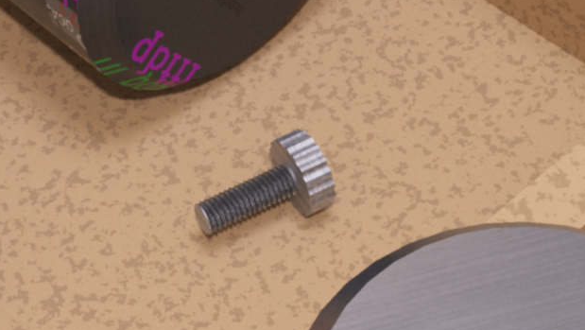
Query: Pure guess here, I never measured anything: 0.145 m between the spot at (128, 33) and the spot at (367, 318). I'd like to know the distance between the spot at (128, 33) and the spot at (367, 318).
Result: Around 0.163 m
